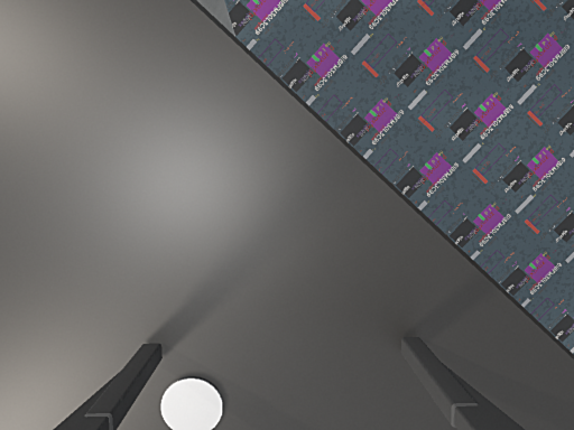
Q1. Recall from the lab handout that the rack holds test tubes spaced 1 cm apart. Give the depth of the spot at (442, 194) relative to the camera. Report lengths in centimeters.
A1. 88.7 cm

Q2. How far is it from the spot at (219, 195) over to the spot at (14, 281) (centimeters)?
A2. 8.8 cm

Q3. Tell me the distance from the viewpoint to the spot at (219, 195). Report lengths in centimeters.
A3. 13.9 cm

